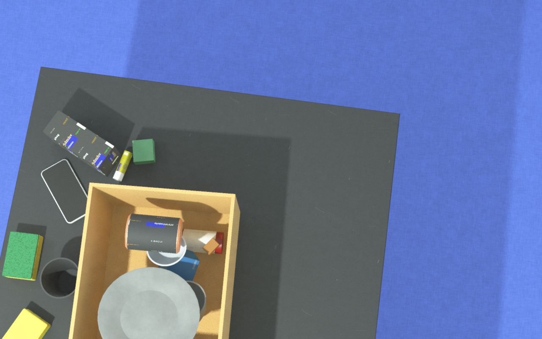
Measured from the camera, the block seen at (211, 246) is 1.8 m away.
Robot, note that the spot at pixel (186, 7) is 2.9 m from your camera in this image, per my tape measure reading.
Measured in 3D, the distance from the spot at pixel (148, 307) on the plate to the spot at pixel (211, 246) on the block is 0.2 m.
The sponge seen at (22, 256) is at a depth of 1.8 m.
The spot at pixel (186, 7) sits 2.9 m from the camera.
